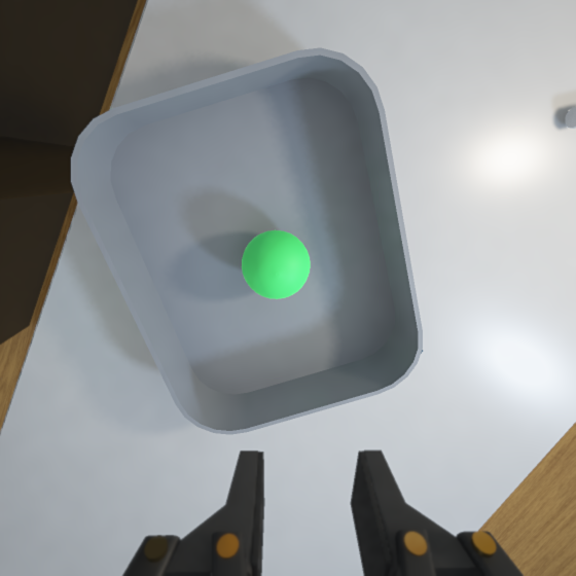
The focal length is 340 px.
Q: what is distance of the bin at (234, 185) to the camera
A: 11.3 in.
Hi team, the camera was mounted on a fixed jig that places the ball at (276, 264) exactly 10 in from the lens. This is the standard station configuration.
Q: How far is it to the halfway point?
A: 5 in.
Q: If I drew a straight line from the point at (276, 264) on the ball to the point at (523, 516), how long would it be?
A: 81.9 in.
